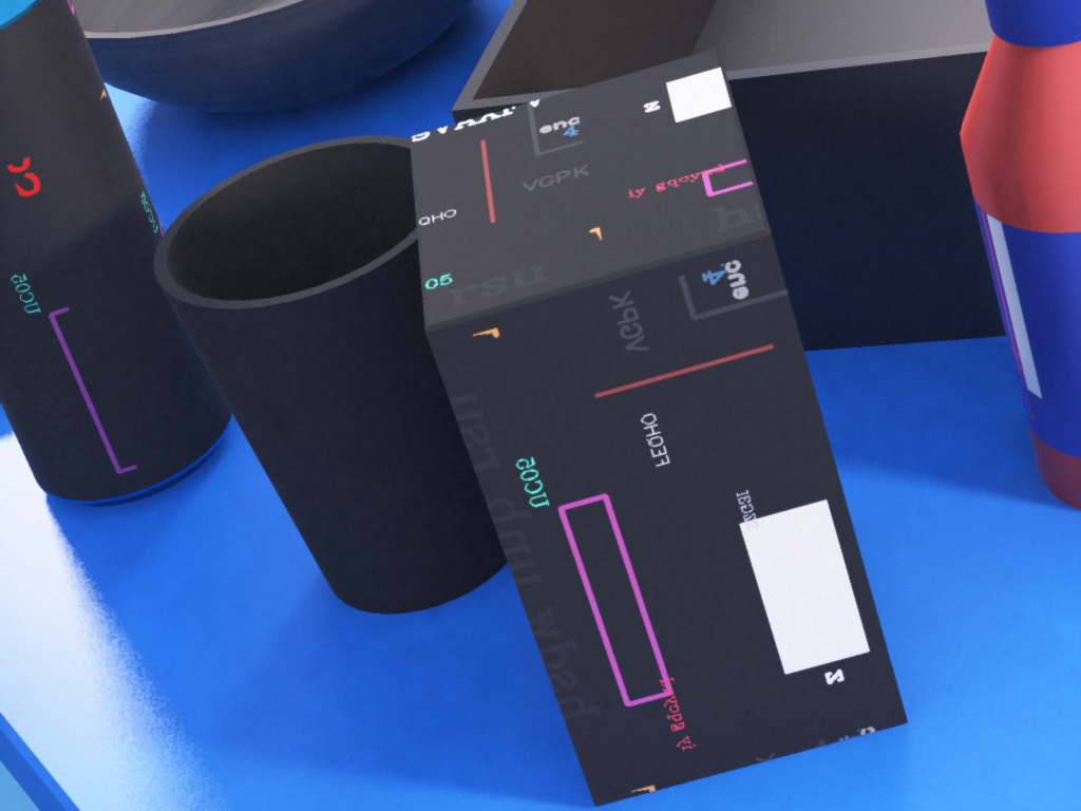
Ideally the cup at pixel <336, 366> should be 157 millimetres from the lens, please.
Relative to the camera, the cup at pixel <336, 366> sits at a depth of 649 millimetres.
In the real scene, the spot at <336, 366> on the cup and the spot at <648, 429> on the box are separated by 99 millimetres, point to point.
